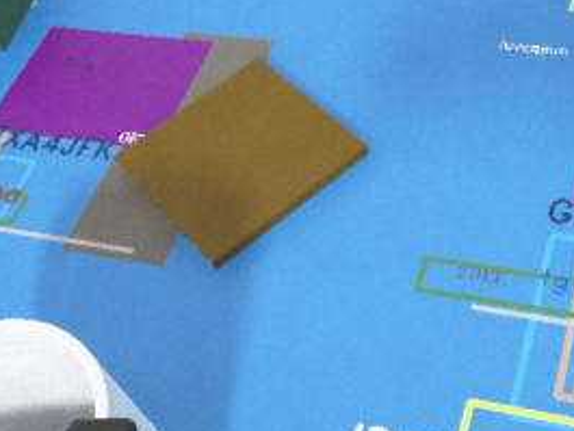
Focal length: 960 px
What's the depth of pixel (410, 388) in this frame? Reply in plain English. The depth is 0.305 m.
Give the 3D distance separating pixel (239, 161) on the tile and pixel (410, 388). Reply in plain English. The distance is about 0.118 m.
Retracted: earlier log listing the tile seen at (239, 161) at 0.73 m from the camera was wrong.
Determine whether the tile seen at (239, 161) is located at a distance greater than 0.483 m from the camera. No.
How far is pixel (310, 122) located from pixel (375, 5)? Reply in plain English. They're about 0.074 m apart.
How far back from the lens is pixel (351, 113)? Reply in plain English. About 0.382 m.
